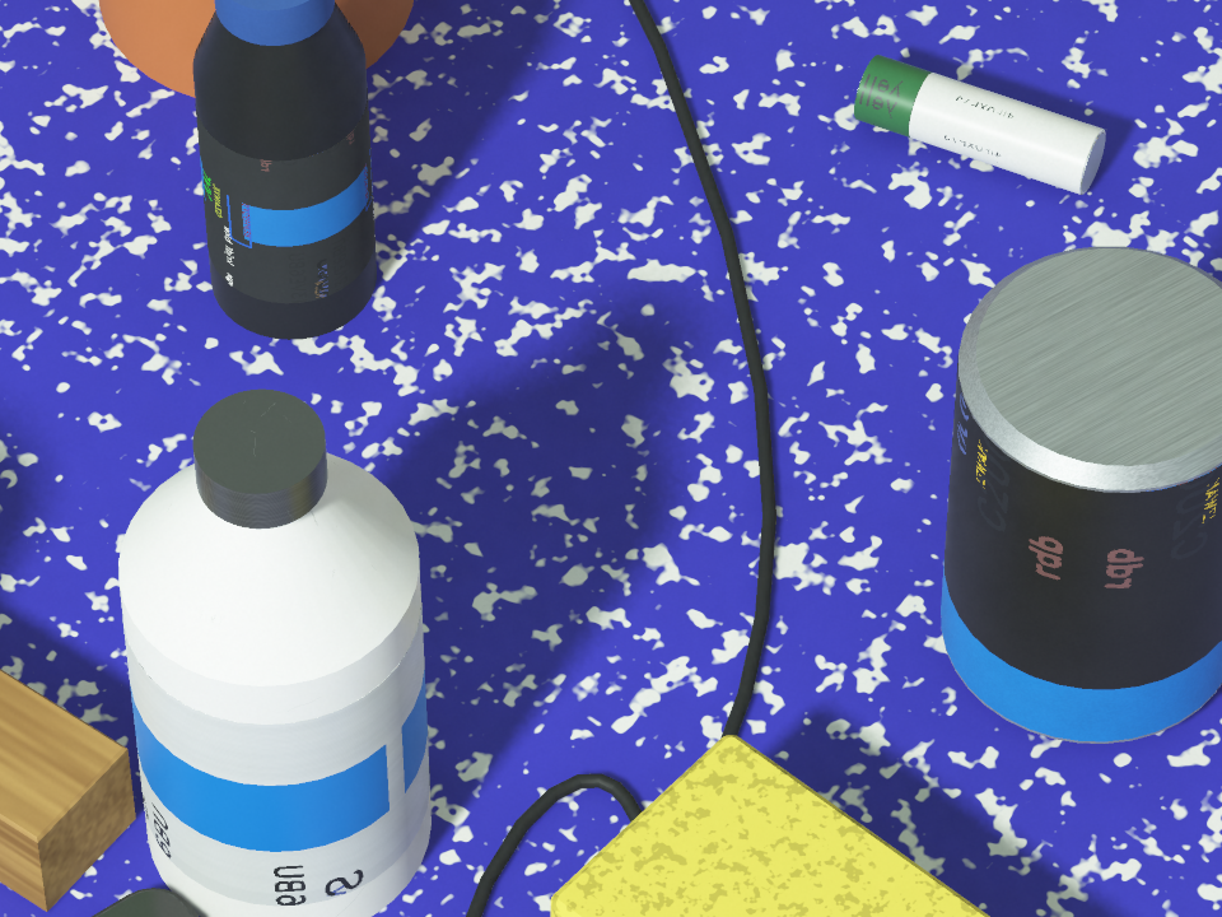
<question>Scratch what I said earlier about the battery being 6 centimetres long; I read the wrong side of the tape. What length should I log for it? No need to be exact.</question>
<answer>7 centimetres</answer>
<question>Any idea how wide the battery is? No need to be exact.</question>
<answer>2 centimetres</answer>
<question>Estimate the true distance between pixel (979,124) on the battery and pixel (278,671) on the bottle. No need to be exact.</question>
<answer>31 centimetres</answer>
